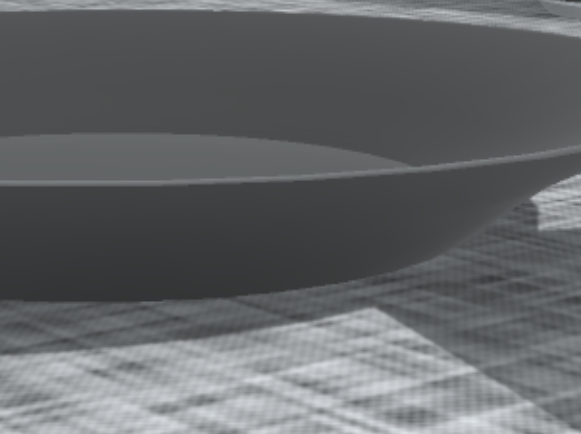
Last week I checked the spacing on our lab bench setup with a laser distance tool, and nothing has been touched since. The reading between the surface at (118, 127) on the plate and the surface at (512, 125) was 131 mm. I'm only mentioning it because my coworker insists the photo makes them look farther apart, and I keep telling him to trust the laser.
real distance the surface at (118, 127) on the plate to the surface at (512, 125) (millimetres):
131
